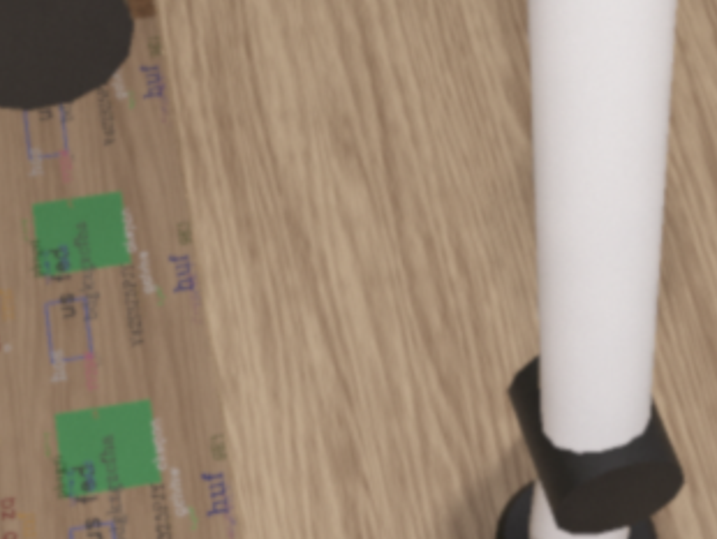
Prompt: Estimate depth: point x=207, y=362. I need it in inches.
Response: Approx. 76.2 inches.

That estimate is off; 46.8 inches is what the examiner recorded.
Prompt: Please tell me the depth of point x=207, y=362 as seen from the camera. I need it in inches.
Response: 46.8 inches.

